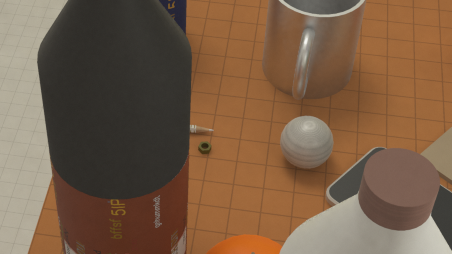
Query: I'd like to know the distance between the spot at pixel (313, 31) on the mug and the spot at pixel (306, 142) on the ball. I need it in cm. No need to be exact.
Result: 9
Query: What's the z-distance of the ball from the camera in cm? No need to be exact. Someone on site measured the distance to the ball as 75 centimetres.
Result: 75
